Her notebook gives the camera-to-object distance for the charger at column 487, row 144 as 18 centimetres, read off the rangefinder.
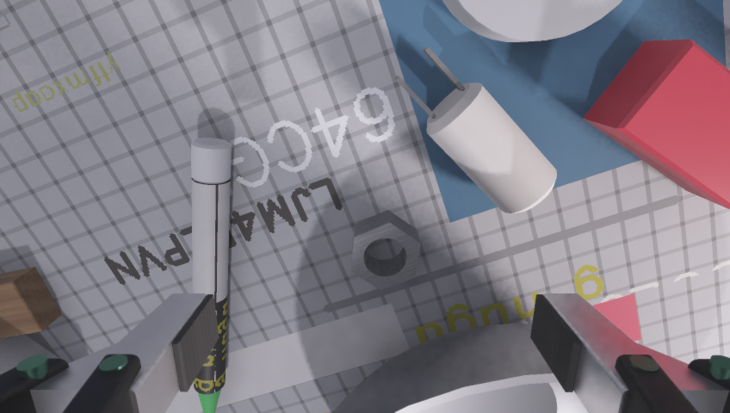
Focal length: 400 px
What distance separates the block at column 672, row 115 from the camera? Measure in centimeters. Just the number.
17.6

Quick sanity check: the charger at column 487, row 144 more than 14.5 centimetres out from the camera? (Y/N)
Y

